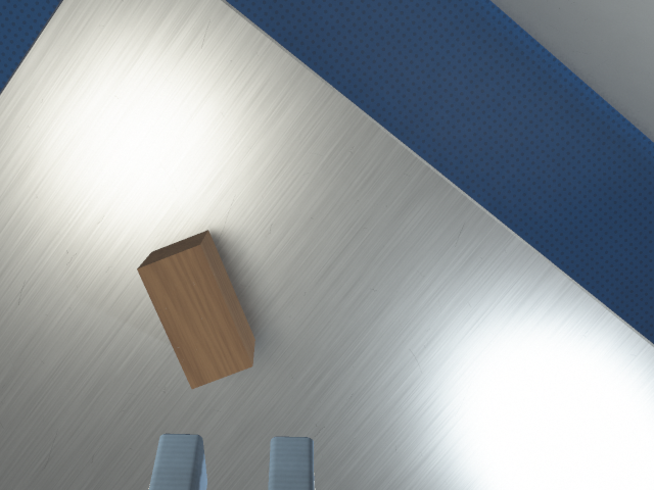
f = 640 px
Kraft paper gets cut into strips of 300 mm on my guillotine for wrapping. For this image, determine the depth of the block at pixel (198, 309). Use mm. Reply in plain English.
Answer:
420 mm or so.
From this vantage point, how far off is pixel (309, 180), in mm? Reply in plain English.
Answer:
Maybe 459 mm.
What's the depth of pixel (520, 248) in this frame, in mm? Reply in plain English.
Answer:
It's 483 mm away.
